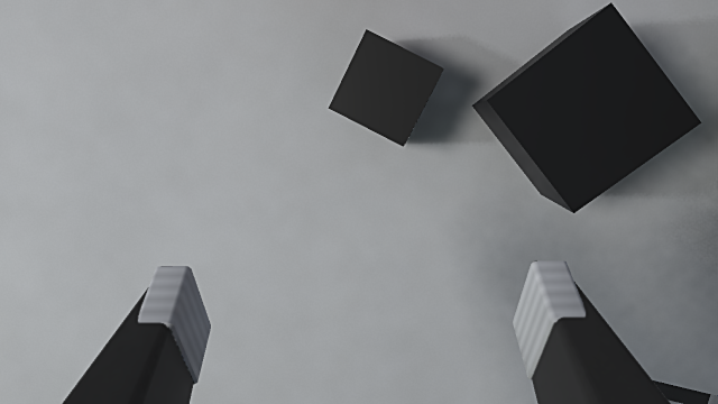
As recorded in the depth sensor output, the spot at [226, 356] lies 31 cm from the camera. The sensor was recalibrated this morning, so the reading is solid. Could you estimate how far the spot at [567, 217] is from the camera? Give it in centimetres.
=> 28 cm
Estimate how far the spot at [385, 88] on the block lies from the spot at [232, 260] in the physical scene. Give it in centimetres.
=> 14 cm
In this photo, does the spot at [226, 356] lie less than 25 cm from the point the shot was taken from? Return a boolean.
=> false
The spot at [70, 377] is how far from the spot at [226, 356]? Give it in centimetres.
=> 10 cm
